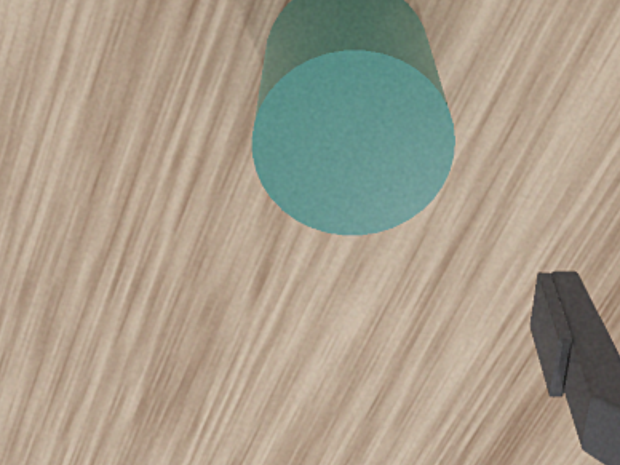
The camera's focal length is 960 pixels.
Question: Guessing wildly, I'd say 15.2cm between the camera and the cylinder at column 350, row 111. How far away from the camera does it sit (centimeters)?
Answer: 18.5cm

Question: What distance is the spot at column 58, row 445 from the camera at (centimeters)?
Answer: 29.4cm

